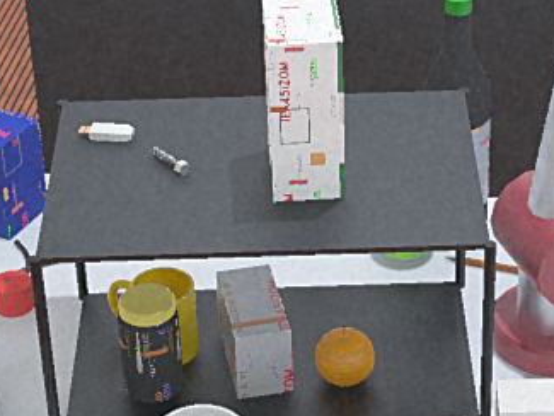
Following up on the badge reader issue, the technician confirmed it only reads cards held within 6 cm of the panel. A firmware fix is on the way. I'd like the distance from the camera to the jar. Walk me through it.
Physical span ≈ 12.3 cm
Edges: (145, 283), (154, 402)
Apparent span = √((154 − 145)² + (402 − 283)²) = 119 px
Focal length ≈ 1900 px
Distance = focal length × physical span ÷ apparent span = 1900 × 12.3 ÷ 119 = 196.4 cm
